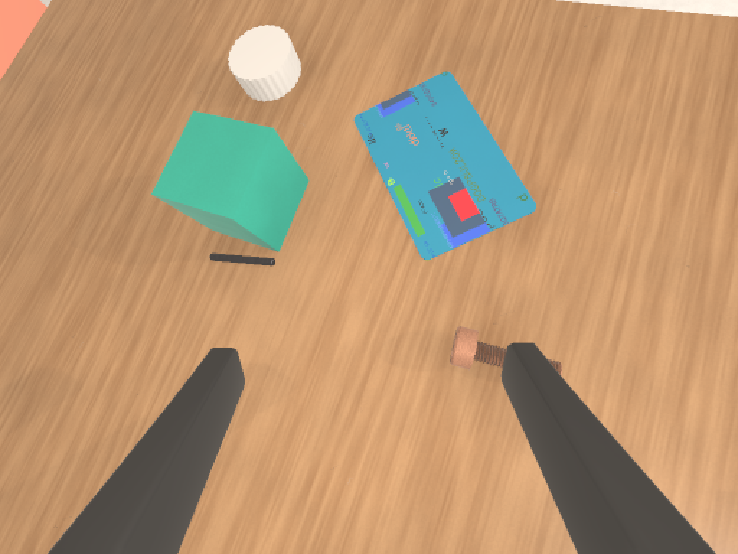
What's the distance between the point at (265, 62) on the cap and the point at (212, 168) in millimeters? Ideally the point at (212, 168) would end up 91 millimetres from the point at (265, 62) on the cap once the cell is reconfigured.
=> 80
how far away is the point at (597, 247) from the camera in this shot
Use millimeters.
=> 136
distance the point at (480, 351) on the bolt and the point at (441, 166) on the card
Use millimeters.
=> 86
